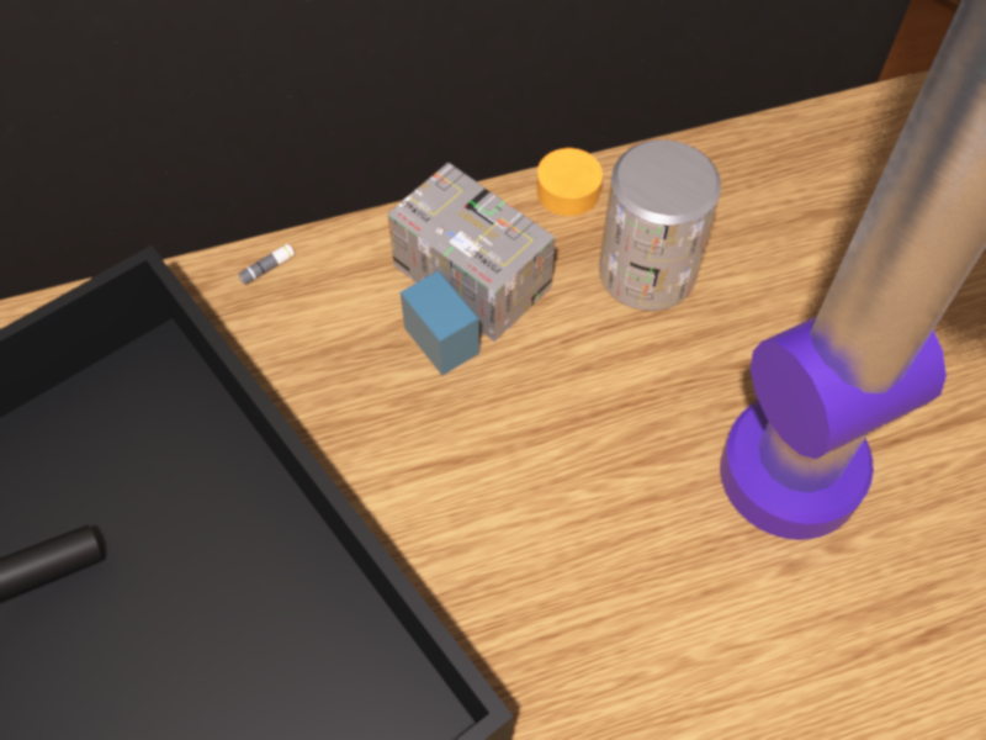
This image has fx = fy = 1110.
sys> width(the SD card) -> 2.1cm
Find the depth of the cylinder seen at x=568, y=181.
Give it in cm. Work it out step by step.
Real span ≈ 4.9 cm
Edge pixels: (537, 182), (600, 182)
Span in pixels = 600 − 537 = 63 px
Distance from the camera = focal length × real span ÷ span in pixels = 1110 × 4.9 ÷ 63 = 86.3 cm
